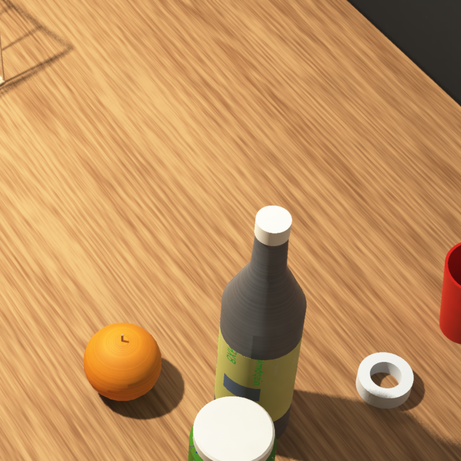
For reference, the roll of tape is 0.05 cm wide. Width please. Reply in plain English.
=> I think there's been a mix-up: it looks like 0.05 meters, not 0.05 cm.
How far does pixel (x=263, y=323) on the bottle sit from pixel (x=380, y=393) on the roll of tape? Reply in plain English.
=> The distance is about 0.23 meters.
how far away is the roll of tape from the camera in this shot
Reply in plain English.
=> About 1.38 meters from the camera.
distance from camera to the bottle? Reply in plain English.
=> Somewhere near 1.21 meters.
